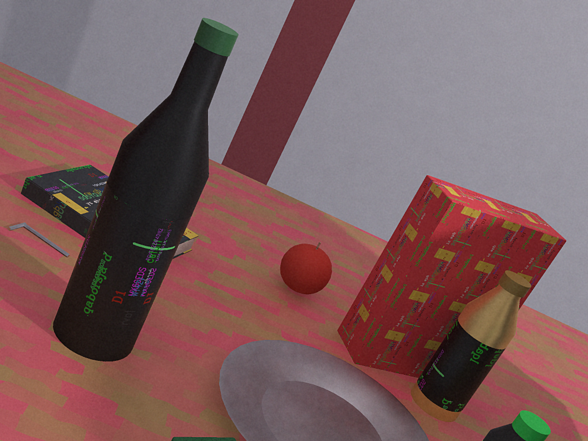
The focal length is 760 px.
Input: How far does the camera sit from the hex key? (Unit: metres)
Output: 0.8 m
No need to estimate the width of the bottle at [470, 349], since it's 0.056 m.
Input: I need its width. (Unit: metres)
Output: 0.056 m
